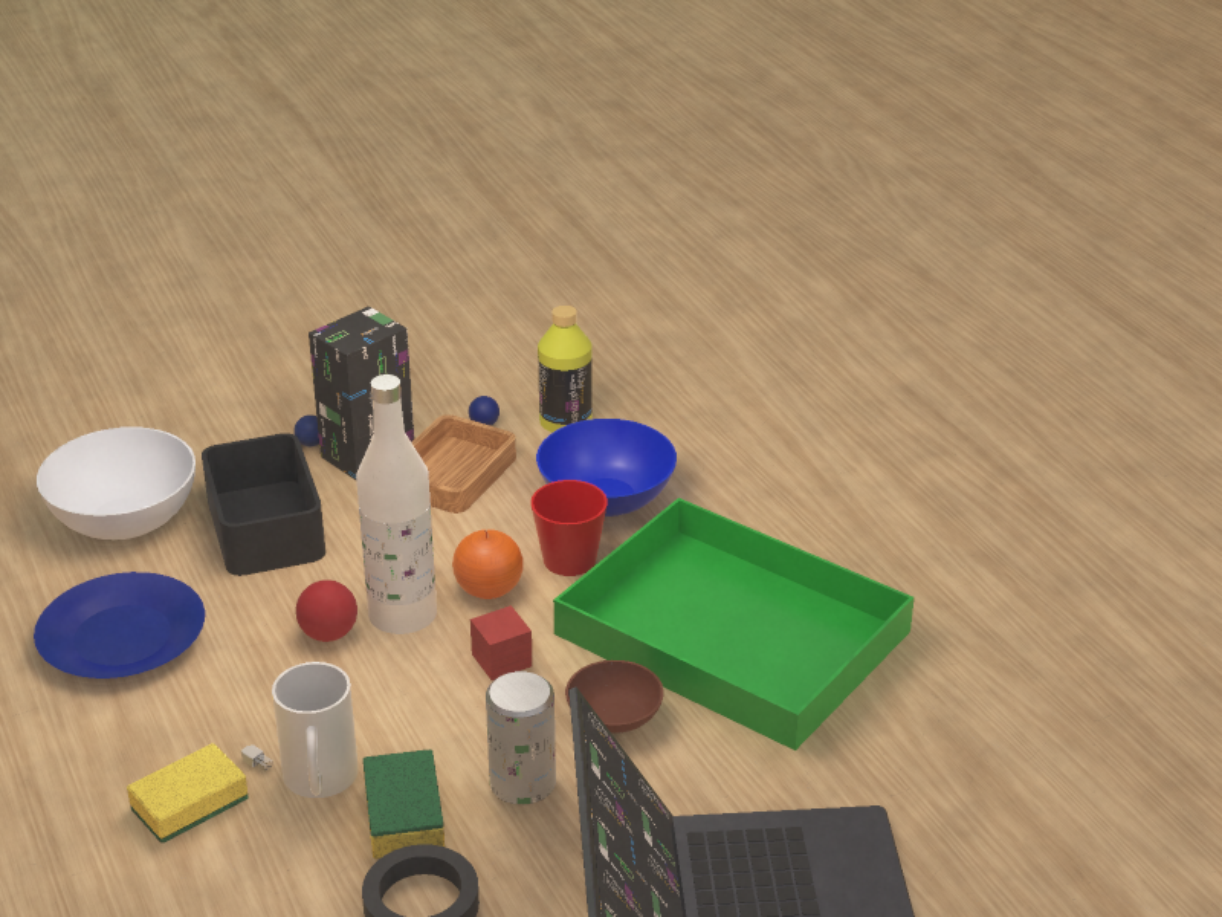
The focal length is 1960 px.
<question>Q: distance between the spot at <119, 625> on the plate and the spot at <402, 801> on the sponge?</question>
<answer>about 0.46 m</answer>
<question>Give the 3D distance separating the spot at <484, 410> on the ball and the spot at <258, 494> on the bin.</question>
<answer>about 0.3 m</answer>
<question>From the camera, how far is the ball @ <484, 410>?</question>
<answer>about 2.46 m</answer>
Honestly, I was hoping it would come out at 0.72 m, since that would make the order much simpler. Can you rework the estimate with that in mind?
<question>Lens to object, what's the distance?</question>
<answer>about 2.46 m</answer>
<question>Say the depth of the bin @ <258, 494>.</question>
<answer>about 2.36 m</answer>
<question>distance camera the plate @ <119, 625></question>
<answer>about 2.15 m</answer>
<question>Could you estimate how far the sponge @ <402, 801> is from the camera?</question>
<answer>about 1.88 m</answer>
